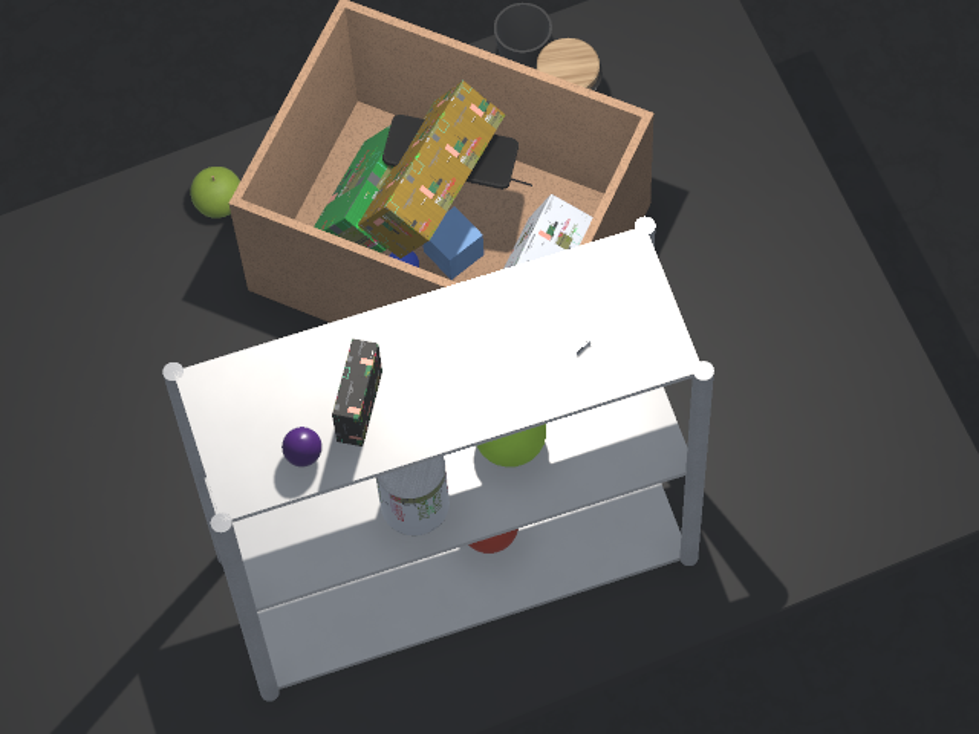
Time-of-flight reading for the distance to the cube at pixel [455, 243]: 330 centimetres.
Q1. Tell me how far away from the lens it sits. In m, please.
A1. From what you told me, 3.3 m.

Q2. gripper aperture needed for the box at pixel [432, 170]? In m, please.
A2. 0.07 m wide.

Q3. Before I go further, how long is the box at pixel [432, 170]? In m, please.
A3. 0.19 m.

